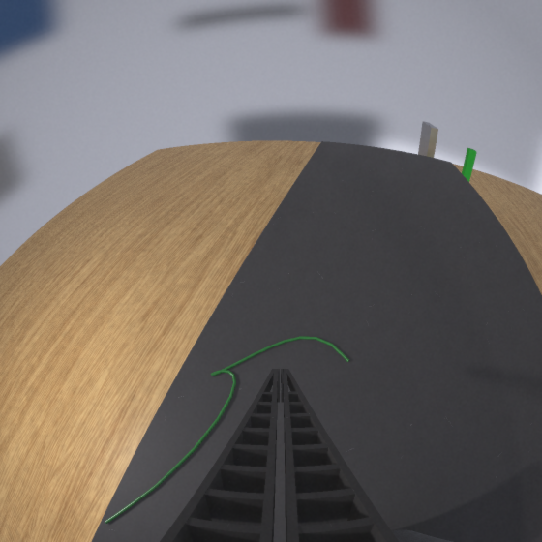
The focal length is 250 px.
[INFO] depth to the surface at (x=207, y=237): 190.9 cm
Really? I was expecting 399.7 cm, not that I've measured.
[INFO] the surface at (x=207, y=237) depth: 190.9 cm
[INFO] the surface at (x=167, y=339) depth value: 123.2 cm
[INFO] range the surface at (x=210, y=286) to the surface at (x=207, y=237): 55.9 cm
